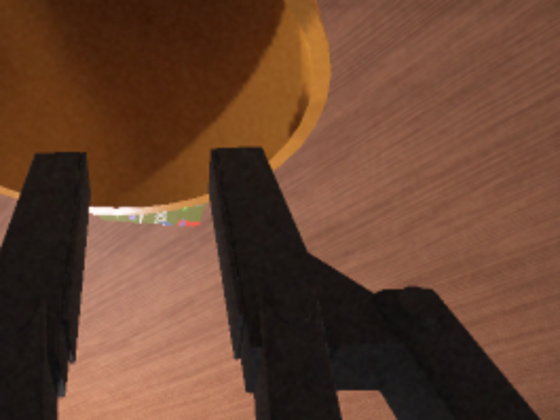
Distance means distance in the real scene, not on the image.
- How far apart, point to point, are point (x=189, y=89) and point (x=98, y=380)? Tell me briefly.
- approx 48 cm
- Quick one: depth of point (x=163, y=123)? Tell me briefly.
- About 14.2 cm.
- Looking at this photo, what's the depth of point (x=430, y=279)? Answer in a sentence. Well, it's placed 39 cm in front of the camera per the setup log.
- The depth is 39 cm.
